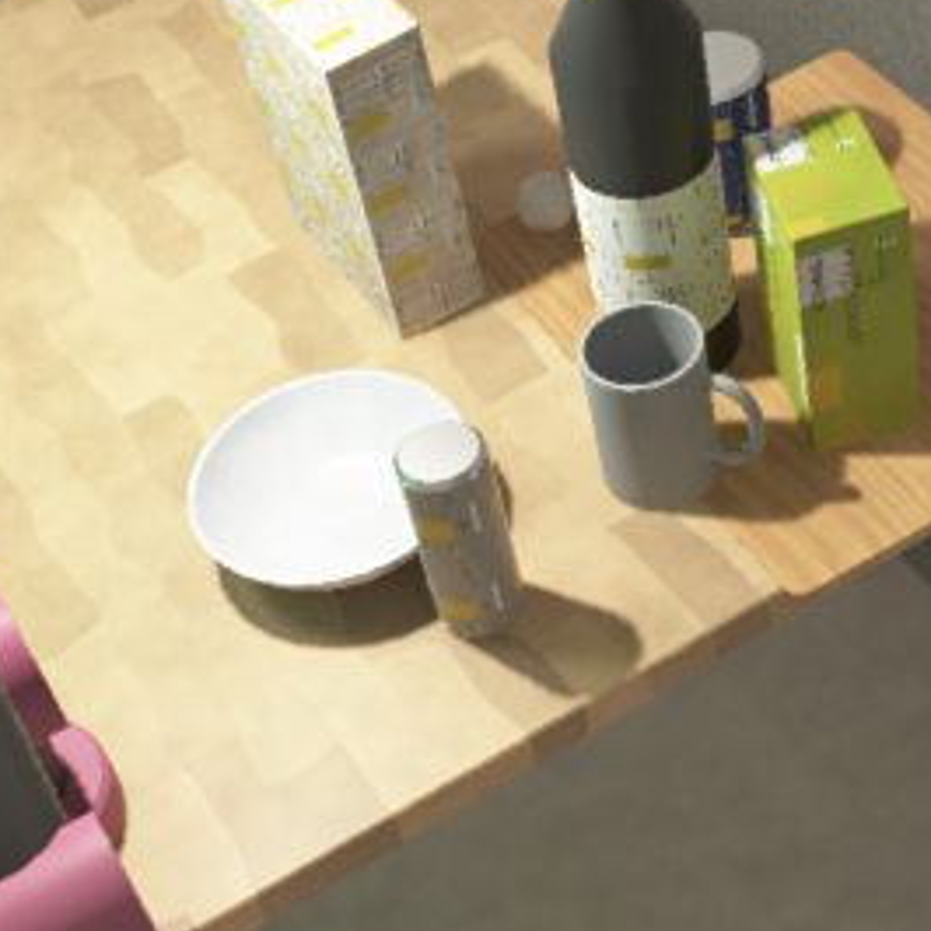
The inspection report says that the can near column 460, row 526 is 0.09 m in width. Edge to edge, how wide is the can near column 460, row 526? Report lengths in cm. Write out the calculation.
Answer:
Actual size ≈ 9.0 cm, as given
Answer: 9.0 cm
